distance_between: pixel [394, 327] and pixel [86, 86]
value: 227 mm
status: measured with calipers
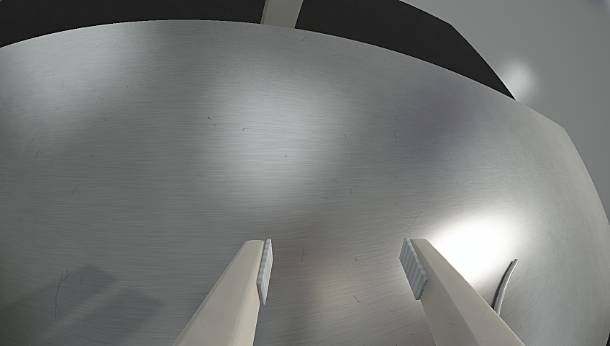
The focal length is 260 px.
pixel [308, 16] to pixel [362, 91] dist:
2092 mm
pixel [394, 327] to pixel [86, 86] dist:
227 mm
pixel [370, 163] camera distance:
150 mm
